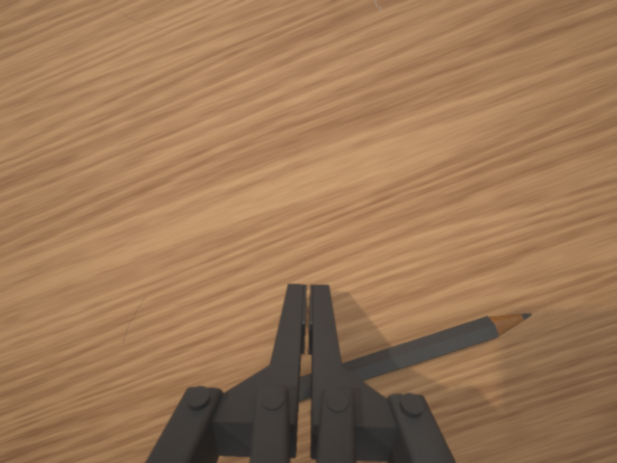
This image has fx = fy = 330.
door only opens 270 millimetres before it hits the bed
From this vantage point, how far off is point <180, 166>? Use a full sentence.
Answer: Along the camera's viewing axis, point <180, 166> is 116 millimetres out.
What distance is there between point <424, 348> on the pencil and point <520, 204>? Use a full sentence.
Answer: The Euclidean distance from point <424, 348> on the pencil to point <520, 204> measures 58 millimetres.
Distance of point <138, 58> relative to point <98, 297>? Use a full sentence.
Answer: The direct distance between point <98, 297> and point <138, 58> works out to 87 millimetres.
